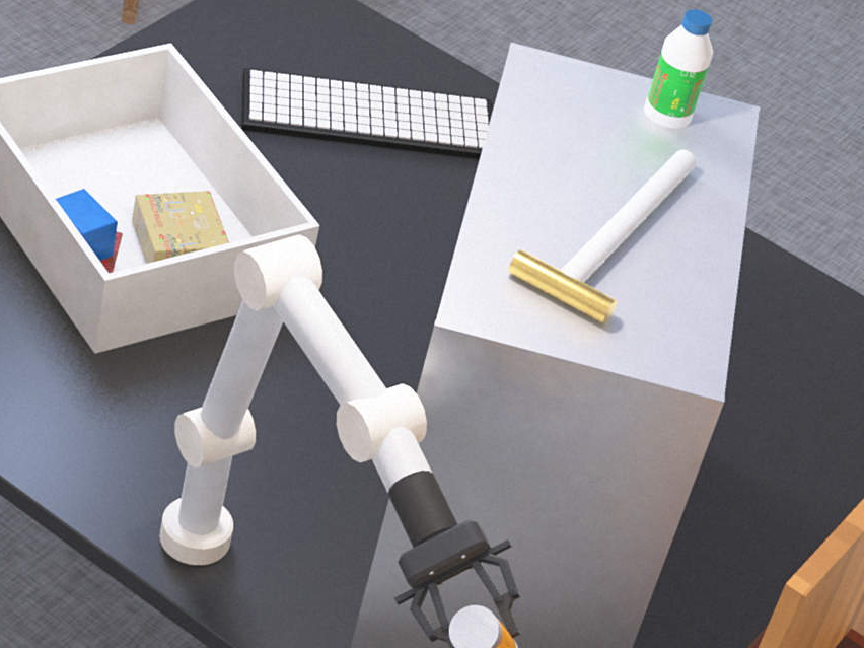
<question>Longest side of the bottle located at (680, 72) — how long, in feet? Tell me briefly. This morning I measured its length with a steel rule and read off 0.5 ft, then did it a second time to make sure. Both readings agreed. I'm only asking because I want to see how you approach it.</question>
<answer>0.5 ft end to end.</answer>
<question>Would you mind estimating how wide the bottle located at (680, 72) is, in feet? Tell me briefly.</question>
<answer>0.2 ft wide.</answer>
